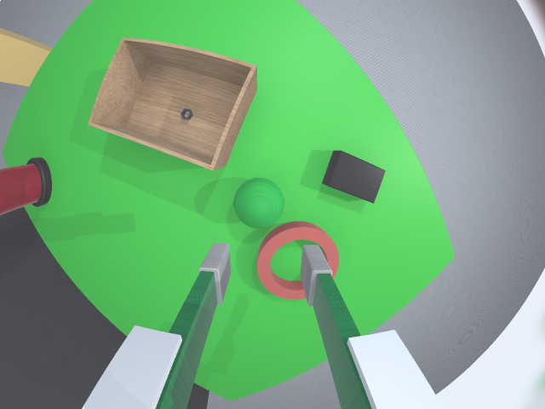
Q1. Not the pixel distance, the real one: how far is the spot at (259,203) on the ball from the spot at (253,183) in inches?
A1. 0.9 in

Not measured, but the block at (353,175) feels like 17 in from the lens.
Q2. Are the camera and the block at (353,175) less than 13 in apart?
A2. Yes

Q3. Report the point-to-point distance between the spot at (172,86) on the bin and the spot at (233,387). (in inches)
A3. 22.8 in

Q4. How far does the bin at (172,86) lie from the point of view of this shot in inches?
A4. 8.9 in

